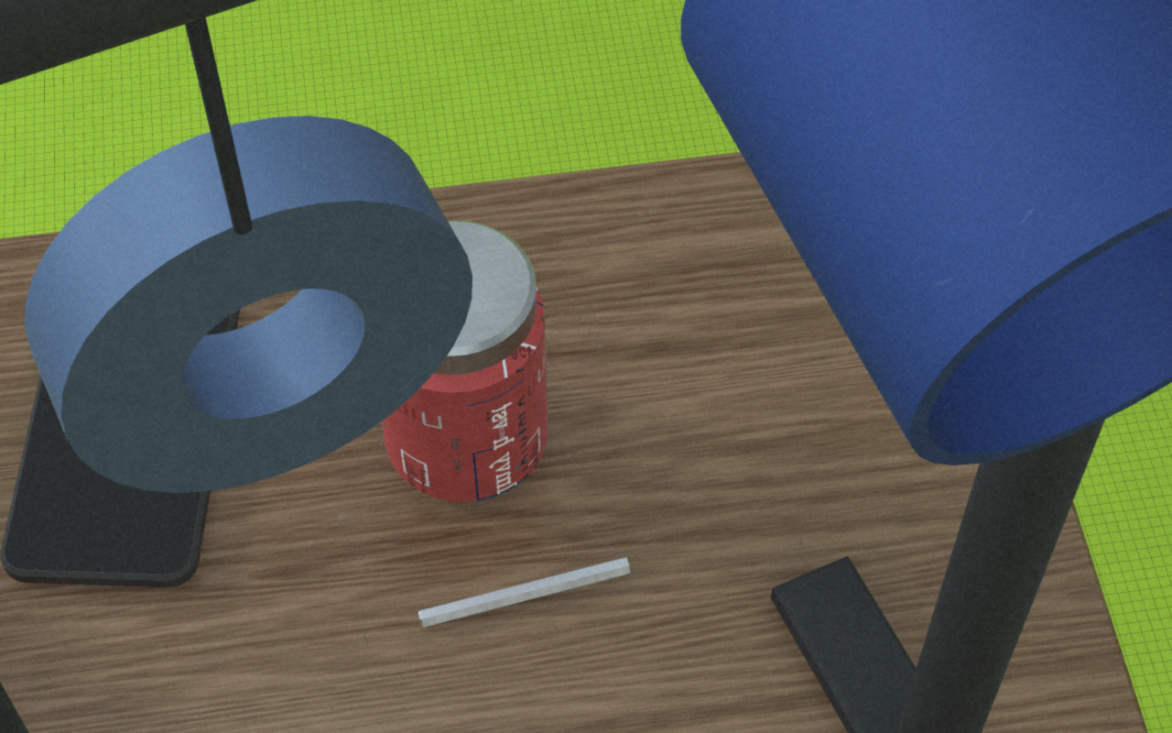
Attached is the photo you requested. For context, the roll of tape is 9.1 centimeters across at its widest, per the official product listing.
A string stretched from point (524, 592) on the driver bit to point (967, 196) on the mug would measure 60.7 centimeters.
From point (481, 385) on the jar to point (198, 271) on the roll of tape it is 48.5 centimeters.
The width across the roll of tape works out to 9.1 centimeters.
